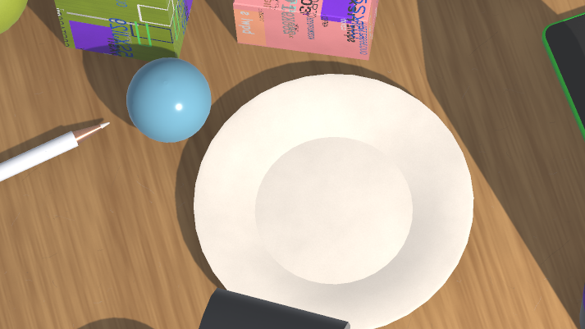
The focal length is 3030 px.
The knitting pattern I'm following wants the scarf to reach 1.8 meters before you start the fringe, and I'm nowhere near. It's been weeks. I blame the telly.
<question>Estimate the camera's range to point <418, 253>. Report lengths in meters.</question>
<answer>2</answer>
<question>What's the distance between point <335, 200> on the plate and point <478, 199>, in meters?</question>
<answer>0.1</answer>
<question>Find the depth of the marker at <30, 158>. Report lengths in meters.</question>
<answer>2</answer>
